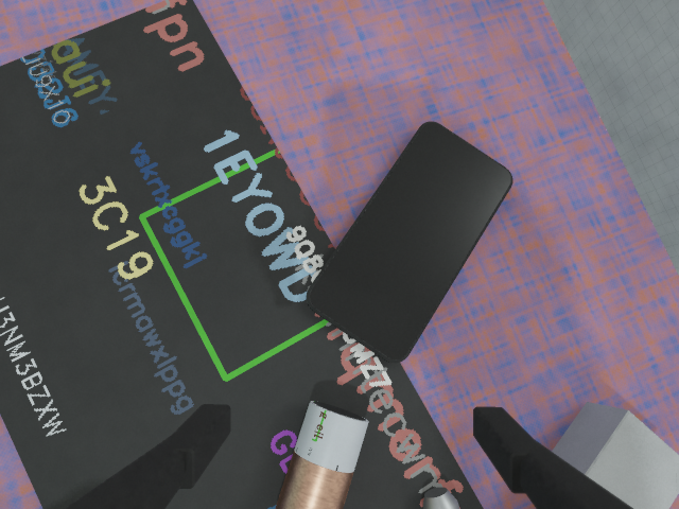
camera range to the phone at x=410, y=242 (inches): 10.8
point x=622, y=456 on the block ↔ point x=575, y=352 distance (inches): 2.5
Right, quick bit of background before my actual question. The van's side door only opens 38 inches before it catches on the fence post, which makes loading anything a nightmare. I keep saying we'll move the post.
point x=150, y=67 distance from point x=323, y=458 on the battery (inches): 10
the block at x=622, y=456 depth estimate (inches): 9.3
